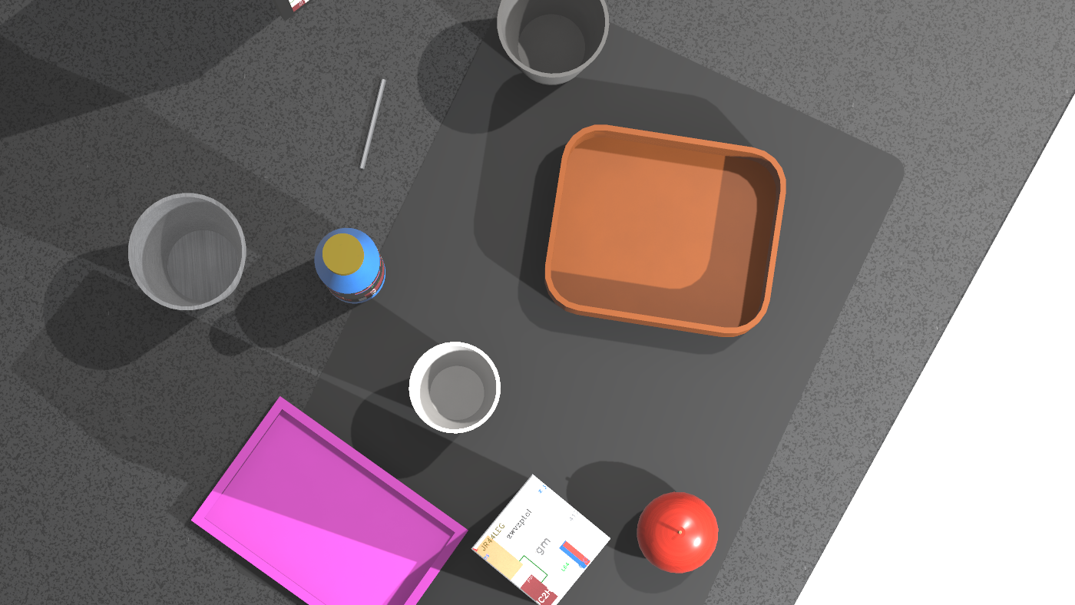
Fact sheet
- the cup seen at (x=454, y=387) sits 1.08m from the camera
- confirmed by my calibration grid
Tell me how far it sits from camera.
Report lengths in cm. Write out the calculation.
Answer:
Distance = 108.0 cm (given)
Answer: 108.0 cm
